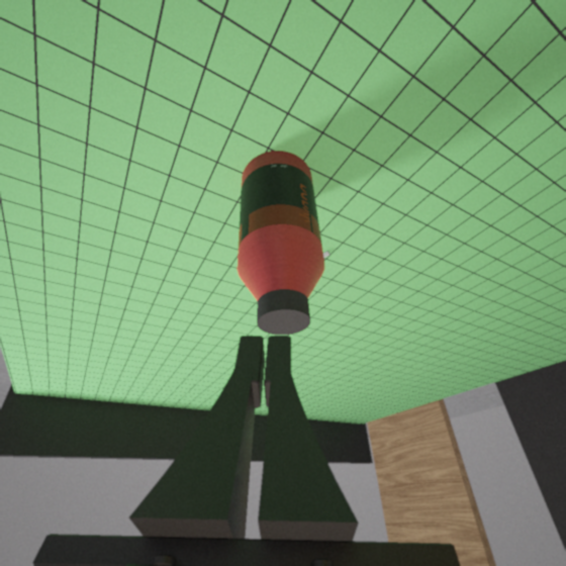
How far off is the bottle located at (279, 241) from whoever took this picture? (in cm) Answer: 17.9 cm.
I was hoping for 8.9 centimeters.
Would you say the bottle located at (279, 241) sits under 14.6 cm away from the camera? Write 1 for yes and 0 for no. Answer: 0
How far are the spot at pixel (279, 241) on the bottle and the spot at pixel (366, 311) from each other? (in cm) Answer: 27.6 cm.
